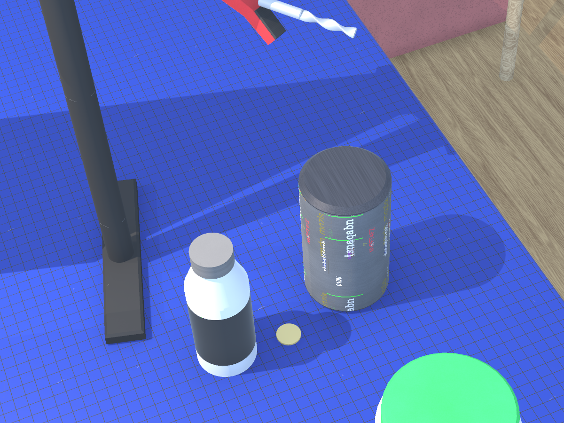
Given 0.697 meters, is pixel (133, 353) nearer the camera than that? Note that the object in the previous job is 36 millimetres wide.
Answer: no
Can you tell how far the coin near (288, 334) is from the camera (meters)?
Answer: 0.87 meters
